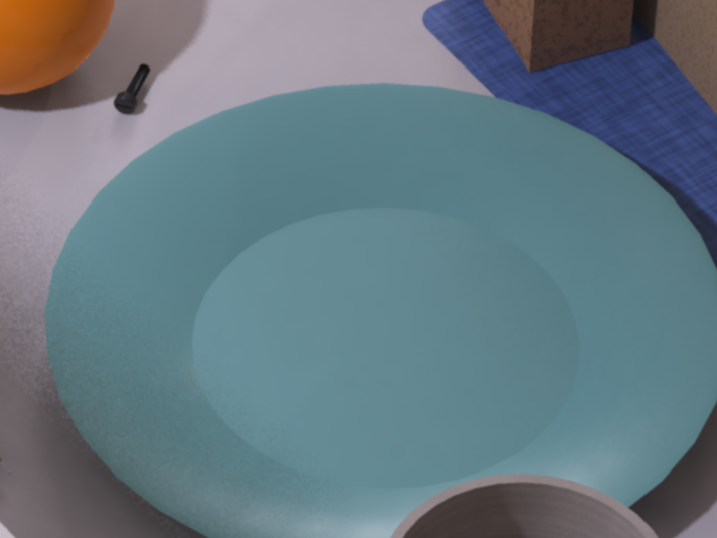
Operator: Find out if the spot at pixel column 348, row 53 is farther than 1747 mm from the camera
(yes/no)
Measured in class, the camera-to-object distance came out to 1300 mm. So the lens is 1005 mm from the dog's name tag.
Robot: no
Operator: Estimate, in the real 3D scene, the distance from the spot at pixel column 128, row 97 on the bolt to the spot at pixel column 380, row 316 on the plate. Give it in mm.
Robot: approx. 129 mm
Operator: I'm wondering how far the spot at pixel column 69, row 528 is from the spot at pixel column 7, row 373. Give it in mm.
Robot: approx. 68 mm
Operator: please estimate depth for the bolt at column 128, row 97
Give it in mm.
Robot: approx. 1272 mm
